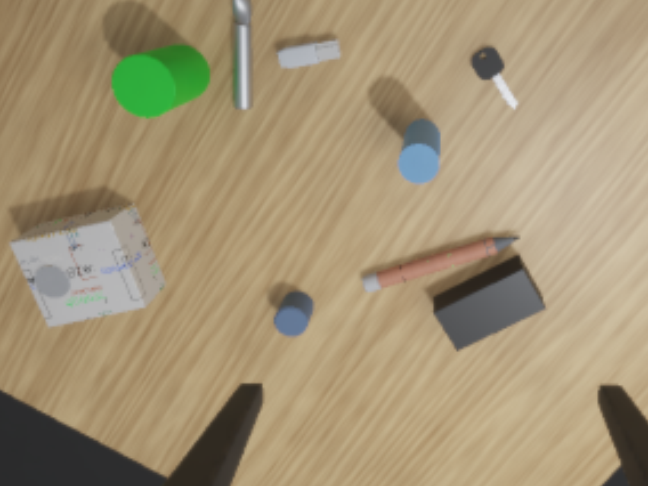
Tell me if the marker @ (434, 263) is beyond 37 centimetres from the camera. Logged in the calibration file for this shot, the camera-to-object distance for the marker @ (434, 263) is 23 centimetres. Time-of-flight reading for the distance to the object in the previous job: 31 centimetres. no
